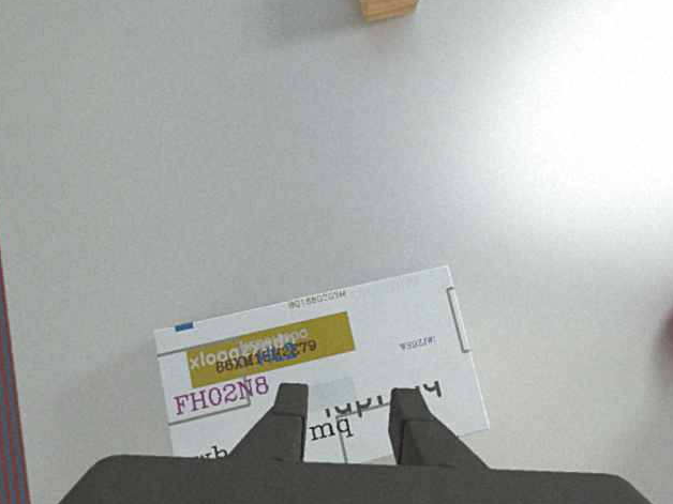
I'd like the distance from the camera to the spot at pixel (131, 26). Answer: 23 cm
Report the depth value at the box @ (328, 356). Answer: 19 cm
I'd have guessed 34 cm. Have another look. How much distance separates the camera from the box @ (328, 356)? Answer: 19 cm
